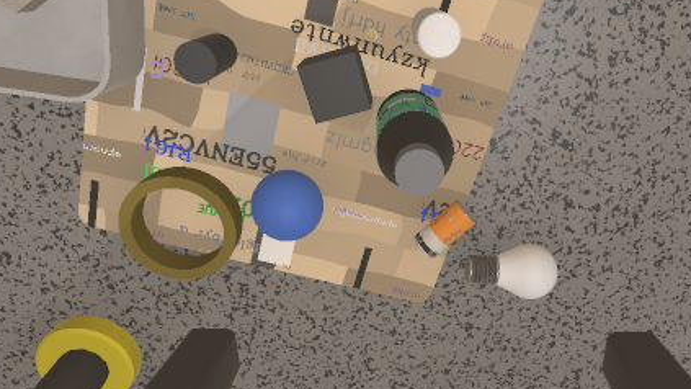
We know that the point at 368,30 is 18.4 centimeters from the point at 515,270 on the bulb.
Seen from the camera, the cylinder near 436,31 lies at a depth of 26.1 centimeters.
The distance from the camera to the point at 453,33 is 26.1 centimeters.
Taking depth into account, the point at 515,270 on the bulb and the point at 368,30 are 18.4 centimeters apart.
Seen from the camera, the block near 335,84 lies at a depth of 29.5 centimeters.
